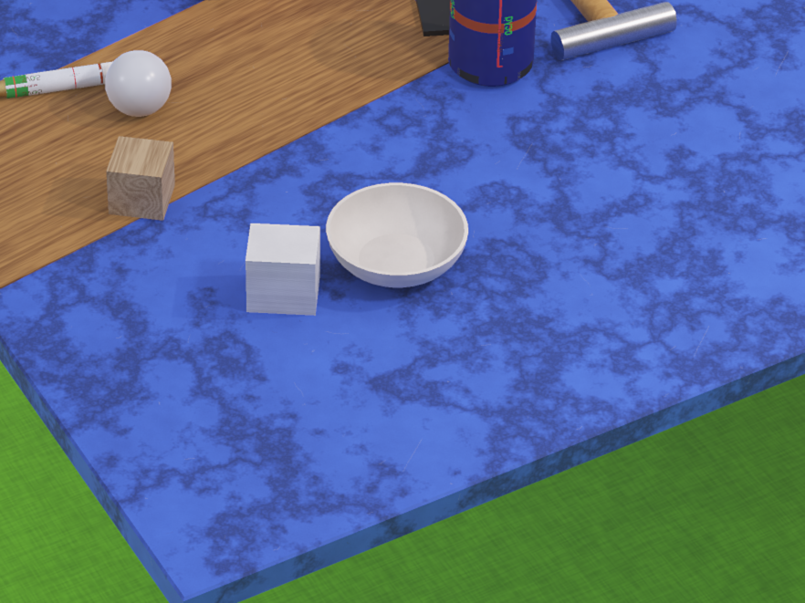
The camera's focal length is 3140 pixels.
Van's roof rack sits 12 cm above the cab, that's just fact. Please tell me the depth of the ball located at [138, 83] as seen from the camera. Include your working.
Physical size ~ 5.4 cm
Endpoints: (112, 102), (163, 64)
Apparent size = sqrt((163 - 112)**2 + (102 - 64)**2) = 64 px
Depth = focal length * physical size / apparent size = 3140 * 5.4 / 64 = 264.9 cm
